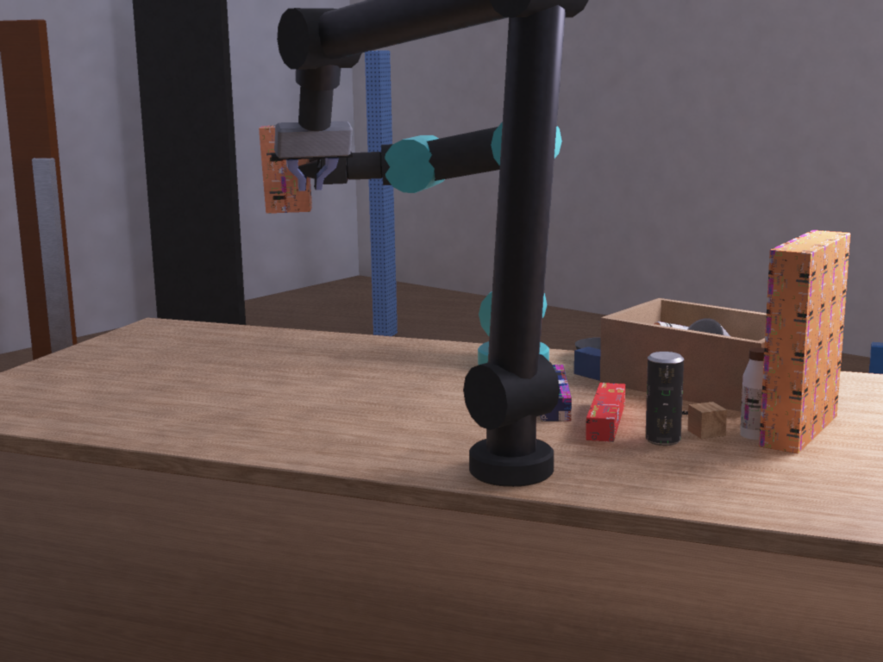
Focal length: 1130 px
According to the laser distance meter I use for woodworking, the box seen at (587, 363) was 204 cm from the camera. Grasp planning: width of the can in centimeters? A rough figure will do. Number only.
5

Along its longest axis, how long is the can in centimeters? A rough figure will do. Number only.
14

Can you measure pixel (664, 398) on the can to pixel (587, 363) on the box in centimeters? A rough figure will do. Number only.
38

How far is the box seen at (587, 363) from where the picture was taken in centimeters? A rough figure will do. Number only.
204

